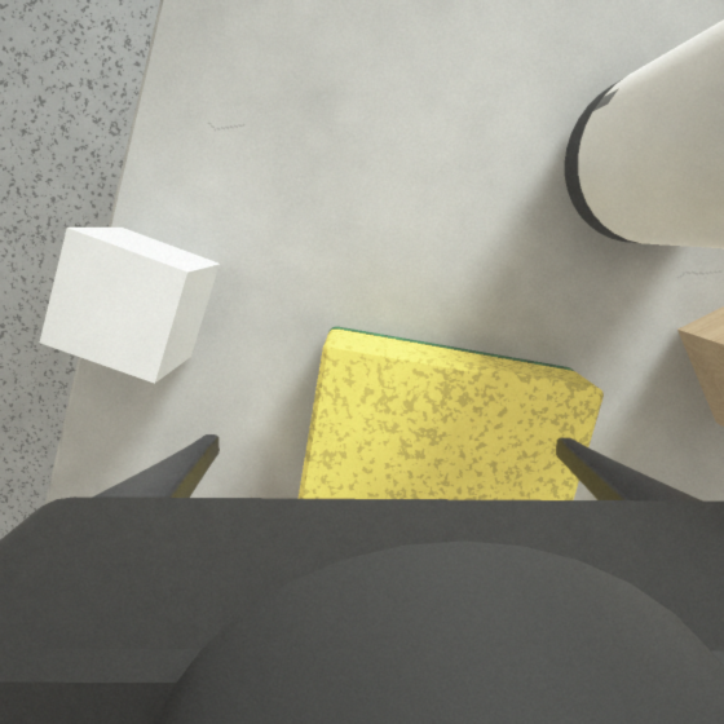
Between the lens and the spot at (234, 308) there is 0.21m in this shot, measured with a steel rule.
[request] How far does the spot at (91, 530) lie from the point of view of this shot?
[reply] 0.075m
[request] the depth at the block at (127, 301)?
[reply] 0.172m
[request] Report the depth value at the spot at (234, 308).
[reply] 0.21m
